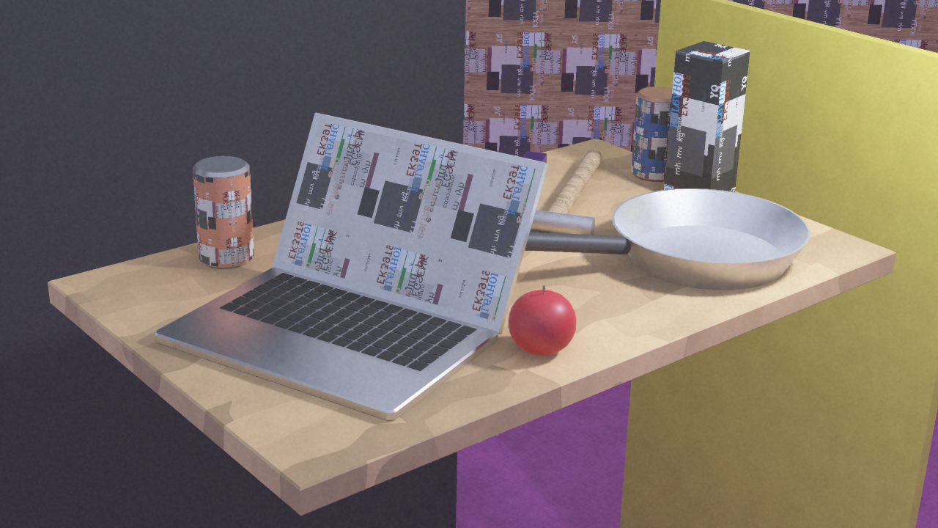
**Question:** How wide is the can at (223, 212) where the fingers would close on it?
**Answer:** Roughly 6 cm

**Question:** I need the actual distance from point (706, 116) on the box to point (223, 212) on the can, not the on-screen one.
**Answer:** Roughly 65 cm

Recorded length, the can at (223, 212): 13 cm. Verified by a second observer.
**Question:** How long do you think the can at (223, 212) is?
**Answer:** 13 cm

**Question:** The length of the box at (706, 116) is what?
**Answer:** Roughly 19 cm

